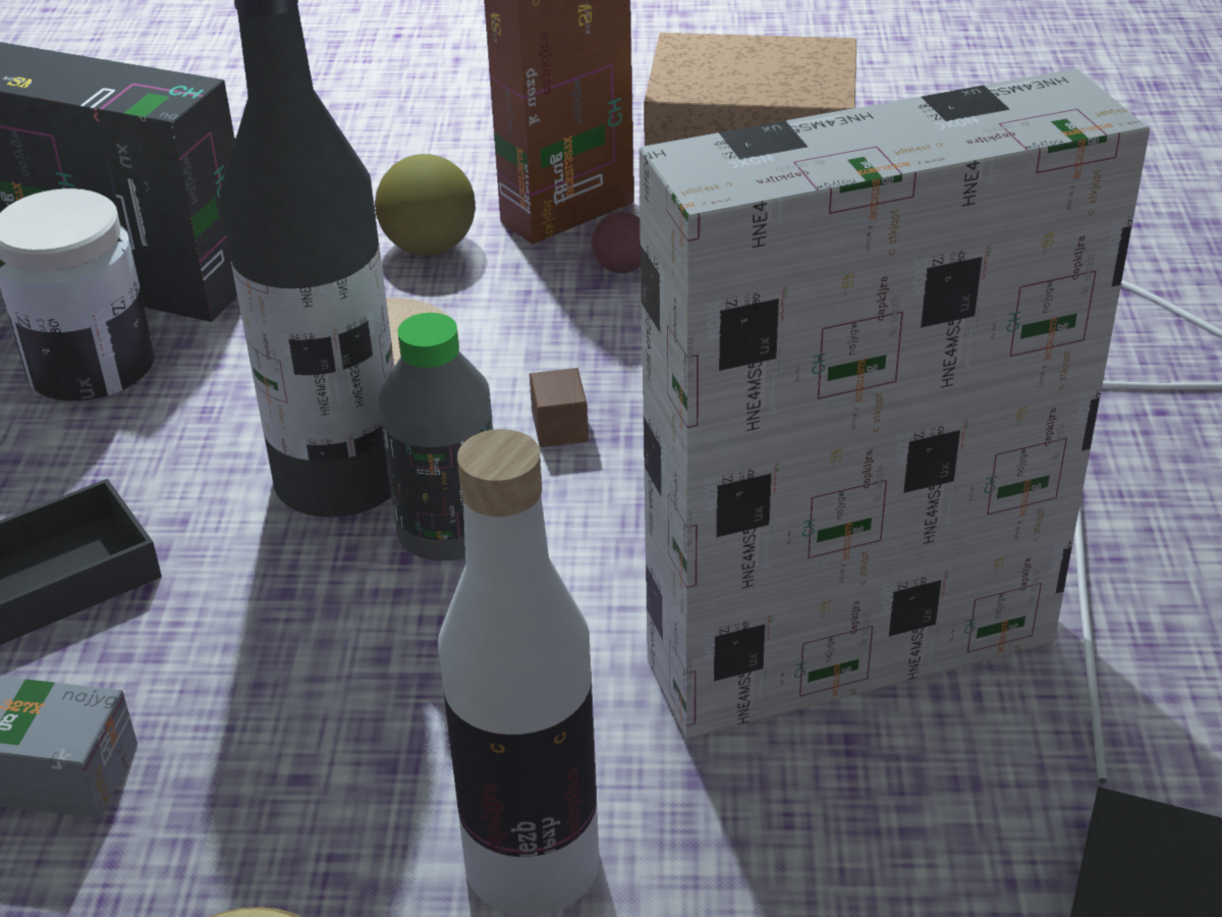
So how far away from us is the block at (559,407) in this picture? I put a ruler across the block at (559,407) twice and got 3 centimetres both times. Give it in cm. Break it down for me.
Real span = 3.0 cm (as stated)
Opposite edges: (531, 410), (587, 404)
Span in pixels = √((587 - 531)² + (410 - 404)²) = 56 px
Focal length ≈ 1750 px
Distance = focal length · real span / span in pixels = 1750 · 3.0 / 56 = 93.8 cm
